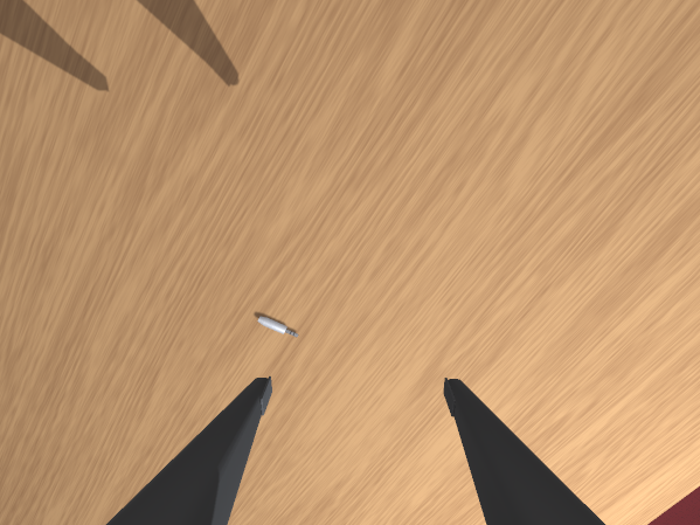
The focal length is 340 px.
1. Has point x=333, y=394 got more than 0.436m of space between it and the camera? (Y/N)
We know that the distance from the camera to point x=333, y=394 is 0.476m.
Y
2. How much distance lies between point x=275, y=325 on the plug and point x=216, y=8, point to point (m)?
0.332m
